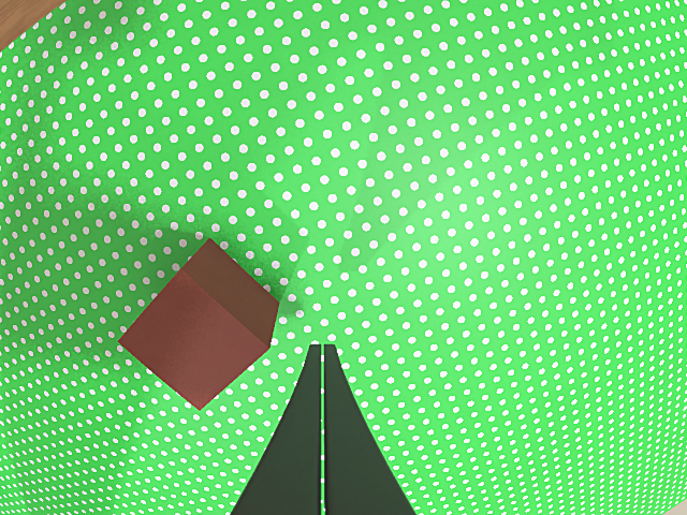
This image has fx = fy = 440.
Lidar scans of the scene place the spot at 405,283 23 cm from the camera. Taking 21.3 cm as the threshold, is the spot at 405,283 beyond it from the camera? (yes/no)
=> Yes.
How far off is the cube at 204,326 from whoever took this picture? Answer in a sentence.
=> That's 17.7 cm.
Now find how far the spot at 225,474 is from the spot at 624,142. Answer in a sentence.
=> I get 32.9 cm.
